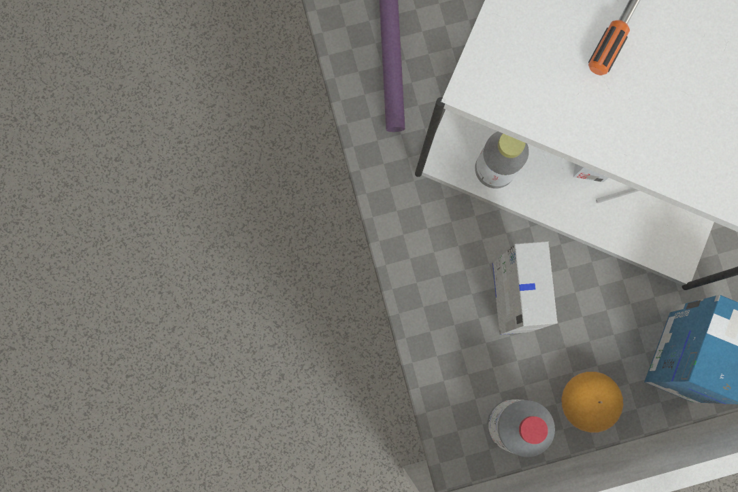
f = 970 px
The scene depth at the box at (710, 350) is 1069 millimetres.
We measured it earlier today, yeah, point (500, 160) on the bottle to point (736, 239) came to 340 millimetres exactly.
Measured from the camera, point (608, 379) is 1132 millimetres away.
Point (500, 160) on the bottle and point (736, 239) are 340 millimetres apart.
